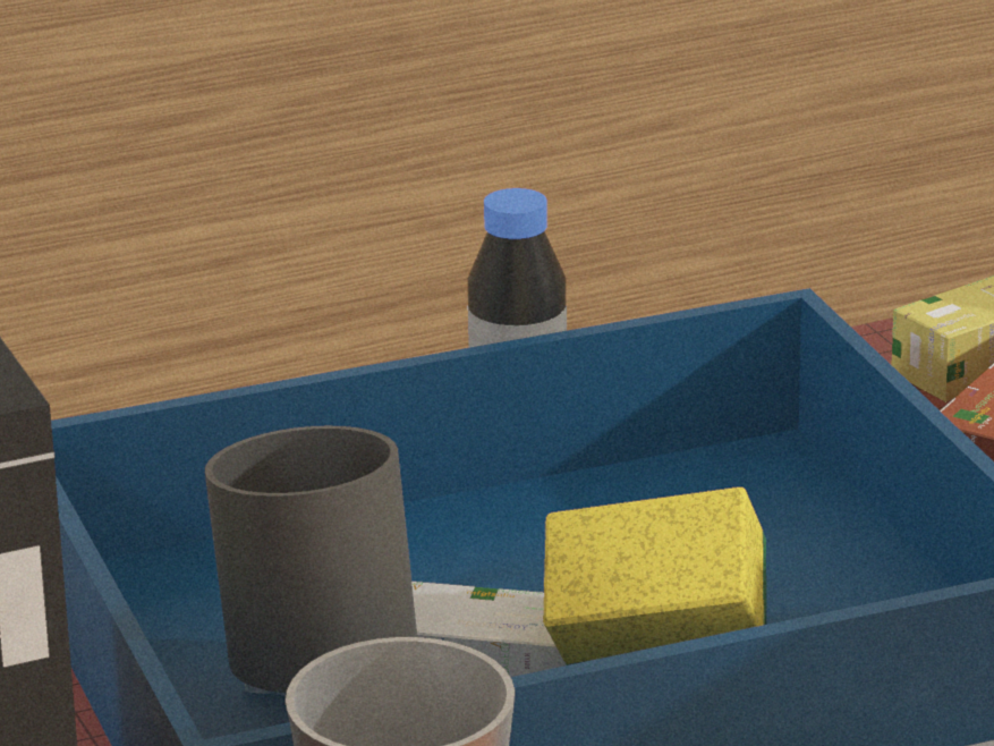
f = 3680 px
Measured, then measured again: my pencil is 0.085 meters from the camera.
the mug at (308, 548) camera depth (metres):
1.5
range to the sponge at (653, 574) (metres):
1.5
